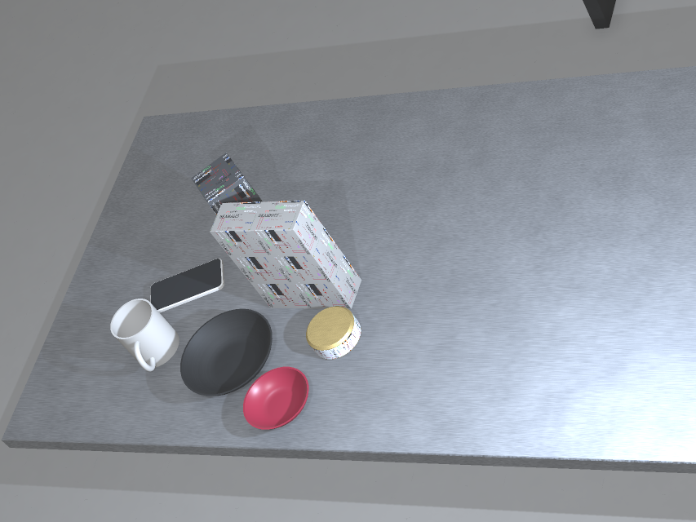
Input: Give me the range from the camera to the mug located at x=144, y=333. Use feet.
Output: 8.7 feet
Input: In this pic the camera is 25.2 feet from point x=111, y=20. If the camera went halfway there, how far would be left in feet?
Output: 12.6 feet
